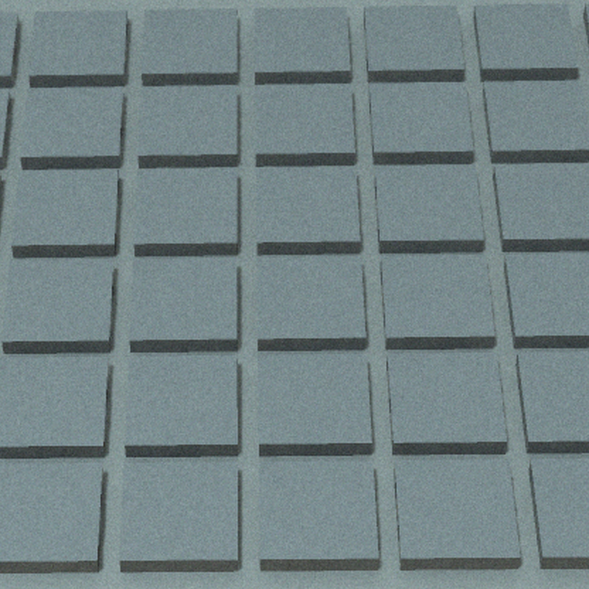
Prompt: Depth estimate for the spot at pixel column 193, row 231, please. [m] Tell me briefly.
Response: Looks like 0.3 m.

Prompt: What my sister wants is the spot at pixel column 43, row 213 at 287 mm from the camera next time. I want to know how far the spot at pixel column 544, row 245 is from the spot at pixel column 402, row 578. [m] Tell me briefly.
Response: Looks like 0.063 m.

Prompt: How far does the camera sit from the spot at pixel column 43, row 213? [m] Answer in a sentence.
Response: The spot at pixel column 43, row 213 sits about 0.302 m away.

